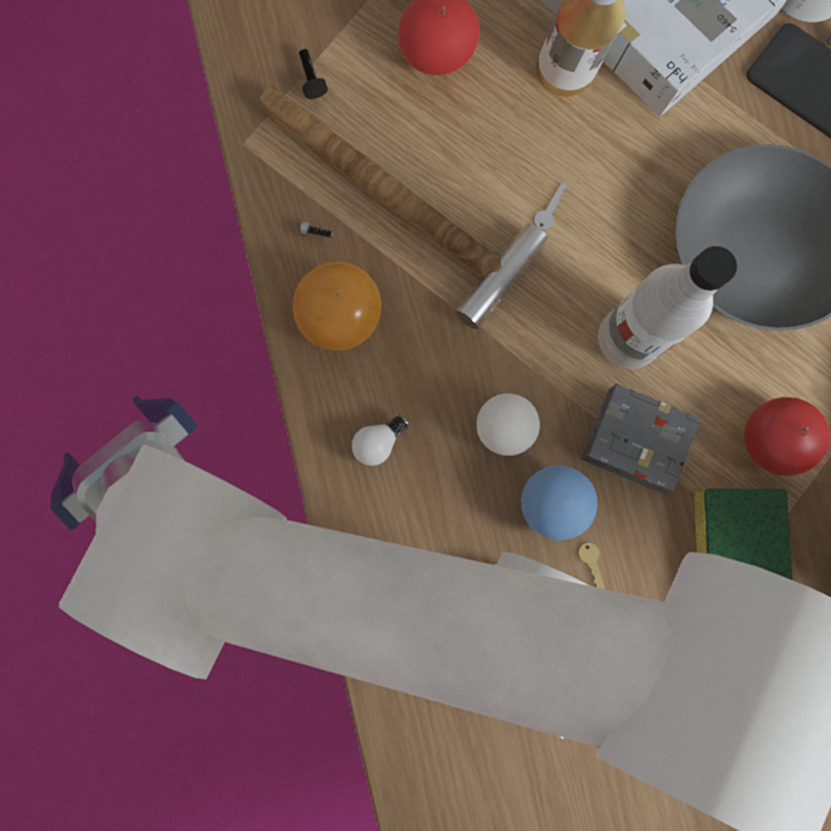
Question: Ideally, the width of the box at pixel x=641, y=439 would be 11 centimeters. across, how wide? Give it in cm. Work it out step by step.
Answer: Distance ≈ 102.0 cm
Opposite edges: (596, 420), (685, 457)
Size in the image = √((685 - 596)² + (457 - 420)²) = 96 px
Focal length ≈ 1120 px
Physical size = distance × size in the image / focal length = 102.0 × 96 / 1120 = 8.7 cm
